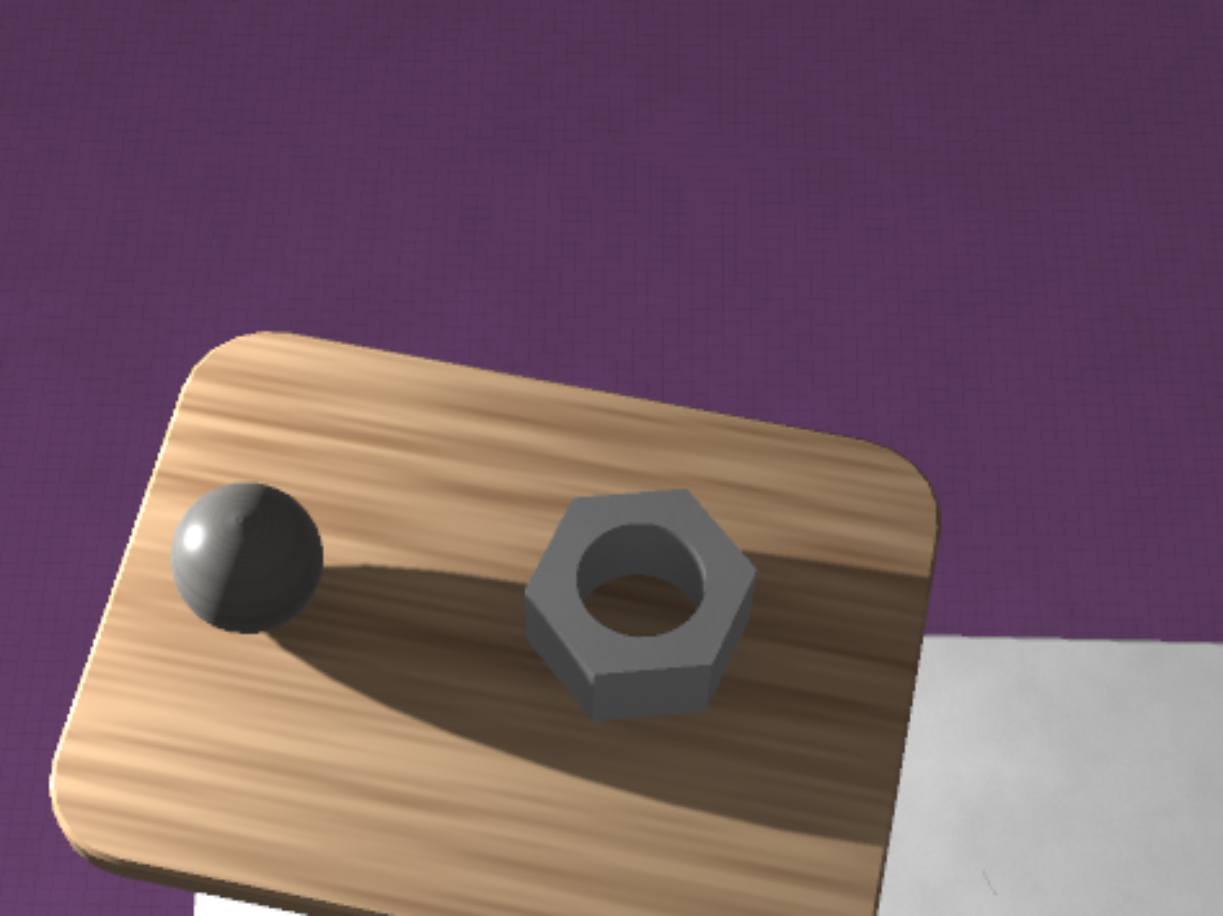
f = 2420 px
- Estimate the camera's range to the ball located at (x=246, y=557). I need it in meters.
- 0.453 m
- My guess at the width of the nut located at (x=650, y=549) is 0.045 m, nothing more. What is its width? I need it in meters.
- 0.043 m
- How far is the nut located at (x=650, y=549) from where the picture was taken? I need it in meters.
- 0.474 m
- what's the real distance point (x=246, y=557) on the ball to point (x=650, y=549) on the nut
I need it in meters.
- 0.079 m
